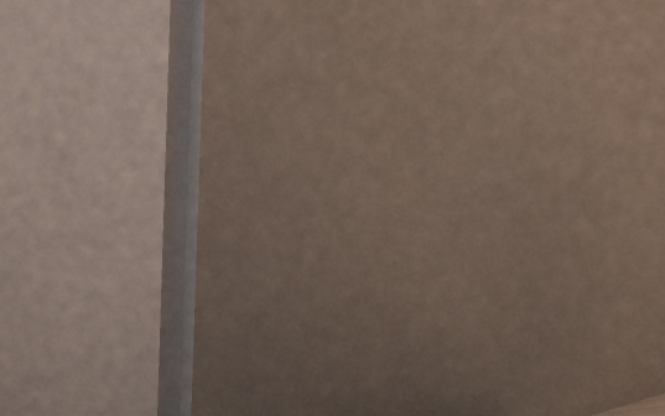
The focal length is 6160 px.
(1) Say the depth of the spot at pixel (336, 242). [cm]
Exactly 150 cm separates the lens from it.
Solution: 150
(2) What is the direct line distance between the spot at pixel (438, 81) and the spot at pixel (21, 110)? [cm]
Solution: 11
